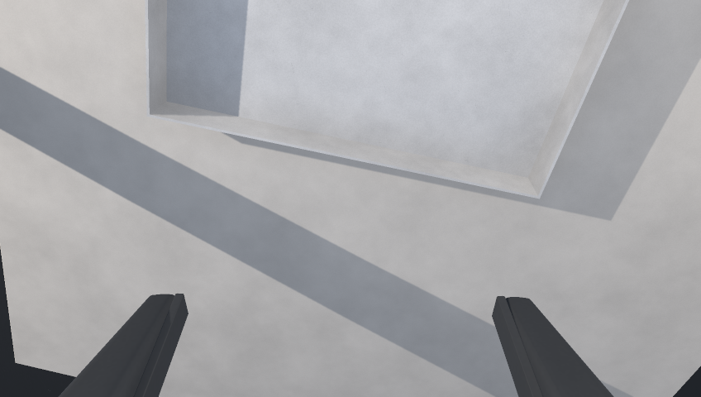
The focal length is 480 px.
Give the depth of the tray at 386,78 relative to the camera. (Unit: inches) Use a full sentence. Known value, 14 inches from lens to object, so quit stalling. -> The distance between the lens and the tray at 386,78 is 14 inches.
